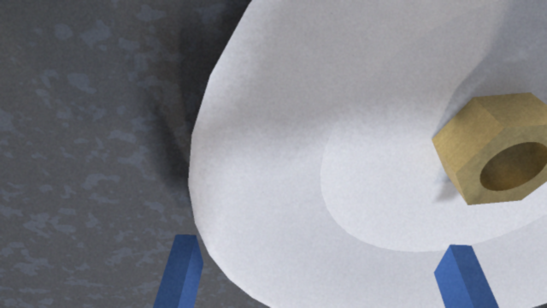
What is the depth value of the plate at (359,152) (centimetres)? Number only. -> 12
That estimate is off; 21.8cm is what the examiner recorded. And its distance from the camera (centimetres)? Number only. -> 21.8
